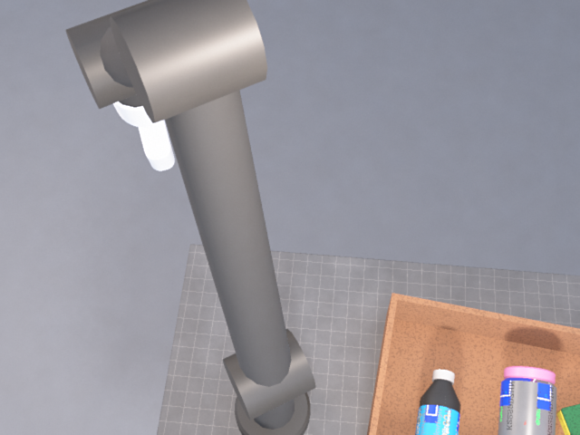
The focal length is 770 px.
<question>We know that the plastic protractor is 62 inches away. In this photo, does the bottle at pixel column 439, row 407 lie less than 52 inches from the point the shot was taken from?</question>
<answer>yes</answer>
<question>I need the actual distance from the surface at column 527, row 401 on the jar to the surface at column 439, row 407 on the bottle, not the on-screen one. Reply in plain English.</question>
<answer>Straight-line distance, the surface at column 527, row 401 on the jar to the surface at column 439, row 407 on the bottle: 5 inches.</answer>
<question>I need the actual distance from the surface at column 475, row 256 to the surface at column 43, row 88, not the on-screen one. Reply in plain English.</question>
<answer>A string stretched from the surface at column 475, row 256 to the surface at column 43, row 88 would measure 50 inches.</answer>
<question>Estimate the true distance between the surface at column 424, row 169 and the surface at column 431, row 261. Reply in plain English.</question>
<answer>Going straight from the surface at column 424, row 169 to the surface at column 431, row 261 covers 10 inches.</answer>
